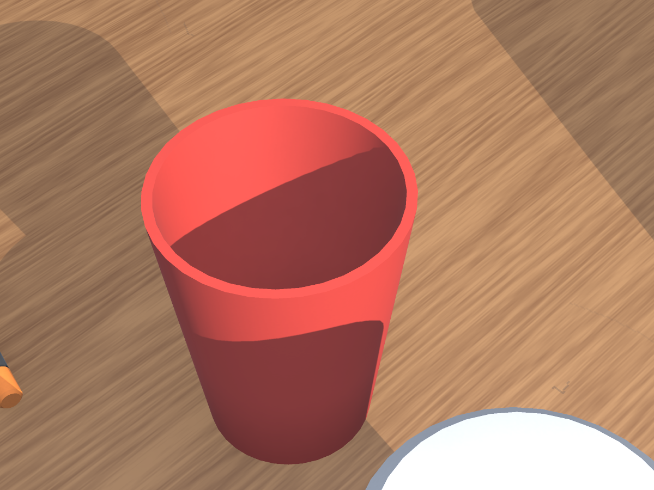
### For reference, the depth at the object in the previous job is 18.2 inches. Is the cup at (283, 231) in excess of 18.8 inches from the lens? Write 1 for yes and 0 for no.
0

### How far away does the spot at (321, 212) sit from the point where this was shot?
The spot at (321, 212) sits about 15.5 inches away.

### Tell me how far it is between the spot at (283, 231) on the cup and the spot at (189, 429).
About 2.8 inches apart.

